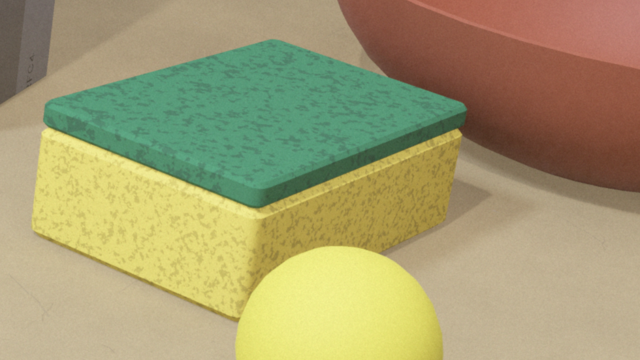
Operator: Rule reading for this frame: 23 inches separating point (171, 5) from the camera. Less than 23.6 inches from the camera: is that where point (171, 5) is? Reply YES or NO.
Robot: YES
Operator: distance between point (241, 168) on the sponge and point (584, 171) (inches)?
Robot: 4.9 inches
